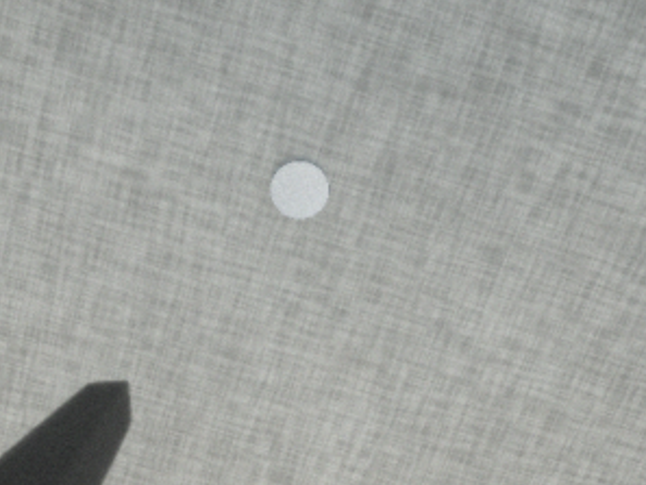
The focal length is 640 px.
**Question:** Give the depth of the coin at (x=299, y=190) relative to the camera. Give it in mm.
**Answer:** 196mm

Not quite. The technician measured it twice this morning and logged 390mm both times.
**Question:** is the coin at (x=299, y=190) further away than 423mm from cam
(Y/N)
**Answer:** N

